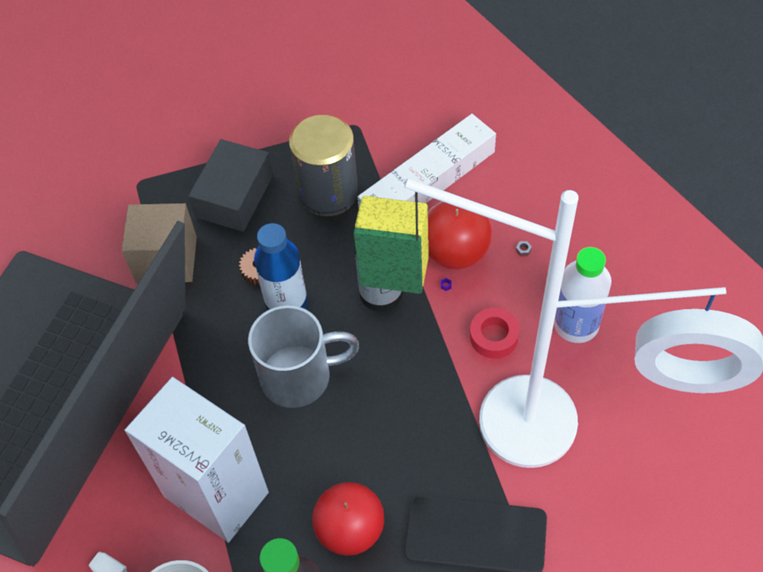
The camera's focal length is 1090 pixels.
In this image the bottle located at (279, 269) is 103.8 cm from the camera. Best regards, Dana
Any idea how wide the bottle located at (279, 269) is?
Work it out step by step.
Depth ≈ 103.8 cm (from the question)
Endpoints: (257, 272), (300, 263)
Size in the image = sqrt((300 - 257)^2 + (272 - 263)^2) = 44 px
True size = depth * size in the image / focal length = 103.8 * 44 / 1090 = 4.2 cm
